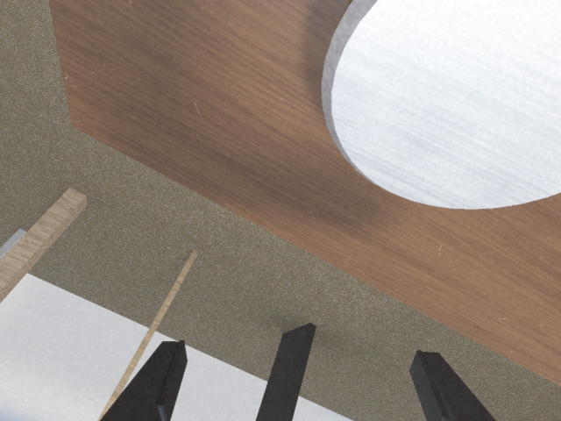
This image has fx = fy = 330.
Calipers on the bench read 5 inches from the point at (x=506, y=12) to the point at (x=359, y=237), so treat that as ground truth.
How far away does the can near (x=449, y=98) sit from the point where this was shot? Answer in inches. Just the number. 3
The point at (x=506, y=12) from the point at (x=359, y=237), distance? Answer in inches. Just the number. 5
